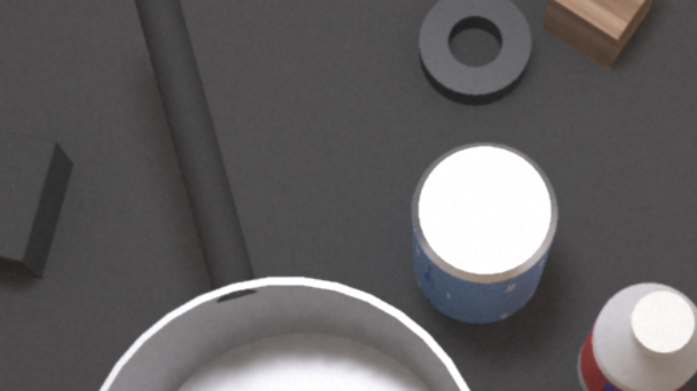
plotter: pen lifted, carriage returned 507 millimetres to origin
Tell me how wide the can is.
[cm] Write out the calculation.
Distance ≈ 73.6 cm
Endpoints: (413, 232), (554, 232)
Span in pixels = 554 − 413 = 141 px
Focal length ≈ 1460 px
Real span = distance × span in pixels / focal length = 73.6 × 141 / 1460 = 7.1 cm
